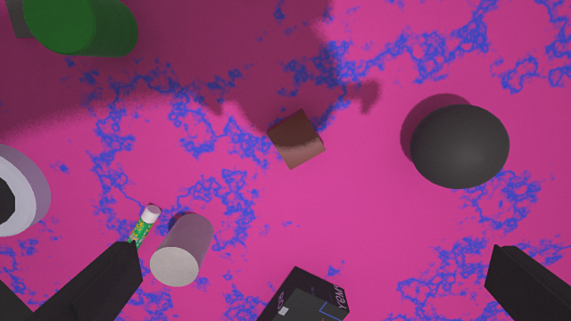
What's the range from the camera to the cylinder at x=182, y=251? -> 22.8 cm
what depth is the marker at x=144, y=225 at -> 26.6 cm
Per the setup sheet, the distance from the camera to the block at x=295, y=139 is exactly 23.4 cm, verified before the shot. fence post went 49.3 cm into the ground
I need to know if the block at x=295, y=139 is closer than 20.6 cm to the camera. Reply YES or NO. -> NO
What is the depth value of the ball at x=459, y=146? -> 19.1 cm
